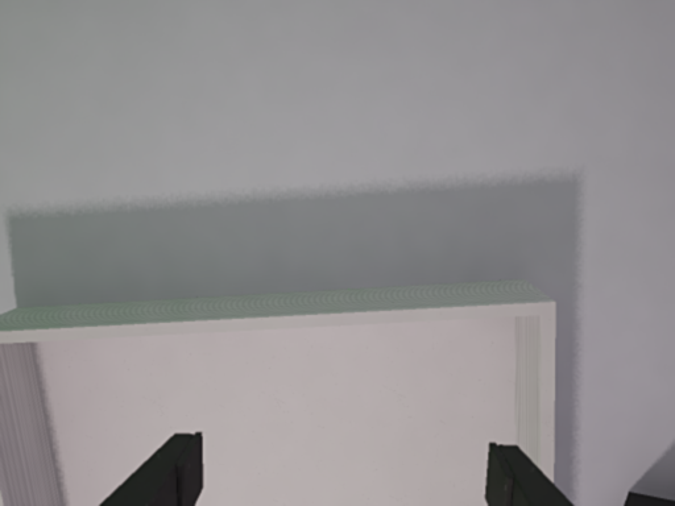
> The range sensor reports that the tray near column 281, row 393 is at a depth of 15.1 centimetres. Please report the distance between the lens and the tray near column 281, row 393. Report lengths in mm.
151 mm
